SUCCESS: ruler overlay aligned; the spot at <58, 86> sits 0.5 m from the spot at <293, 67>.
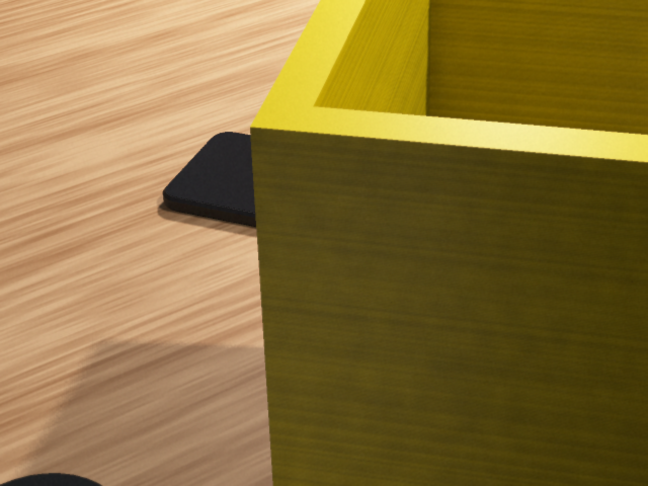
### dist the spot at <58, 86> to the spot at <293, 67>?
0.5 m

